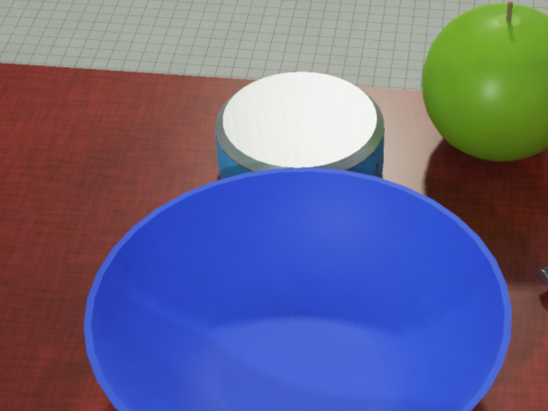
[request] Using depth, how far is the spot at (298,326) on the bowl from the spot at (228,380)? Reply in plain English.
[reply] Straight-line distance, the spot at (298,326) on the bowl to the spot at (228,380): 0.044 m.
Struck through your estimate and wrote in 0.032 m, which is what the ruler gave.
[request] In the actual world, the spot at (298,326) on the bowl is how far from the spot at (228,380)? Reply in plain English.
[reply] Between the spot at (298,326) on the bowl and the spot at (228,380), the distance is 0.032 m.
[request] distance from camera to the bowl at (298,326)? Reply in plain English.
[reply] The bowl at (298,326) has a depth from the camera of 0.429 m.
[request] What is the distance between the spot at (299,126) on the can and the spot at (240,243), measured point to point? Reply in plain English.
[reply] In the real scene, the spot at (299,126) on the can and the spot at (240,243) are separated by 0.055 m, point to point.
